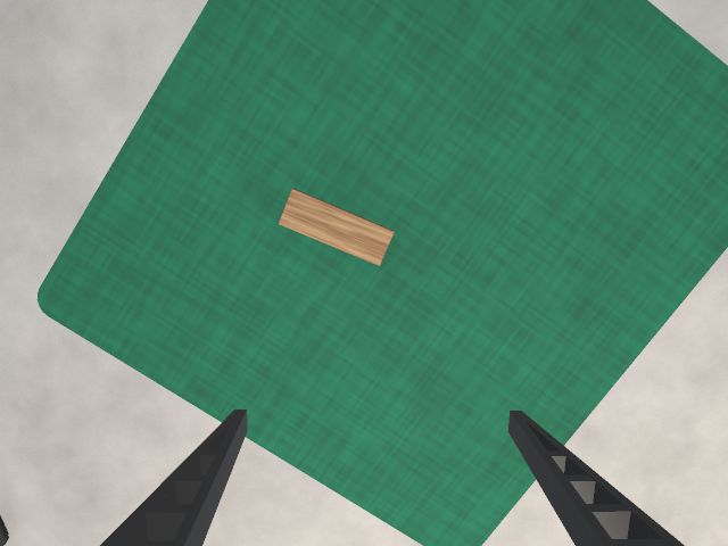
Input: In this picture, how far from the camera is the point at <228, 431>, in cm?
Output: 14.6 cm
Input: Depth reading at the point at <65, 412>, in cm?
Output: 35.6 cm
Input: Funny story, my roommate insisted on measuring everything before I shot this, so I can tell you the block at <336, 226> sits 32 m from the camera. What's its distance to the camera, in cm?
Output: That 32 m doesn't fit this picture. I'd estimate 32 cm.
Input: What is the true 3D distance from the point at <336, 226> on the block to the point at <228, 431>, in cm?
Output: 19.2 cm
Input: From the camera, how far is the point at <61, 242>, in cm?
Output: 33.3 cm
